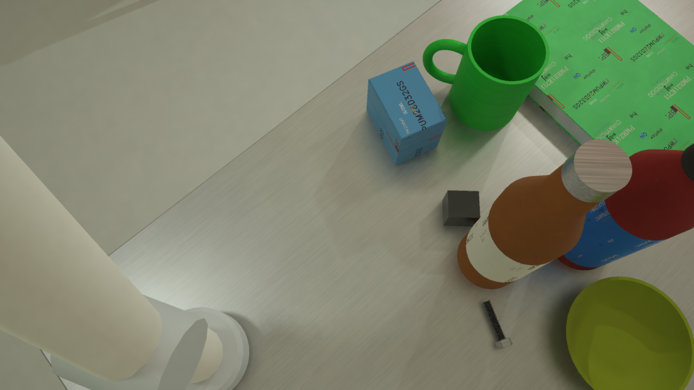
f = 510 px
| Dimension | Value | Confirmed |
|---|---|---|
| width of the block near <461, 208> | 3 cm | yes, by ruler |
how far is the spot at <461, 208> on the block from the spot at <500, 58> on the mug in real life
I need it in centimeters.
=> 15.1
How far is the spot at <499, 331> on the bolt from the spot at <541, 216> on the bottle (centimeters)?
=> 15.7
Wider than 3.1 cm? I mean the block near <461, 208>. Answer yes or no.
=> No
